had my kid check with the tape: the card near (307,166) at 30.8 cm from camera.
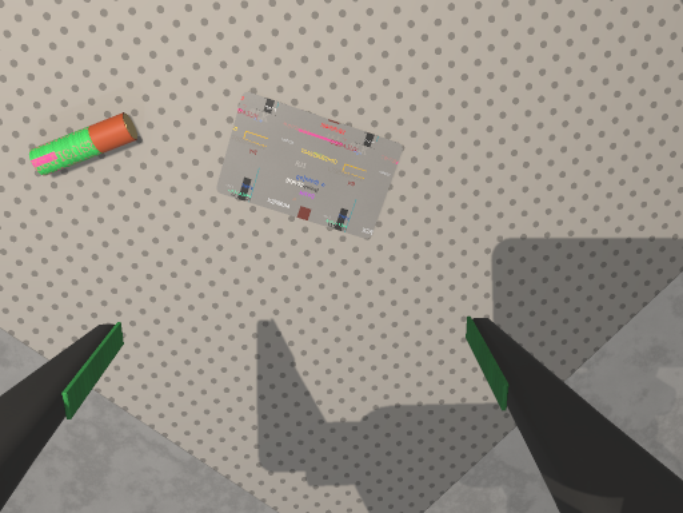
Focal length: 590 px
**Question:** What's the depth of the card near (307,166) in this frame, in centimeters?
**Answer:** 30.8 cm.

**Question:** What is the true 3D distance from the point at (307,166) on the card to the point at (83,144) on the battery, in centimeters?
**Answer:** Approximately 10.9 cm.

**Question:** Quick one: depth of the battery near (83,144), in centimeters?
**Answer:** Approximately 28.5 cm.

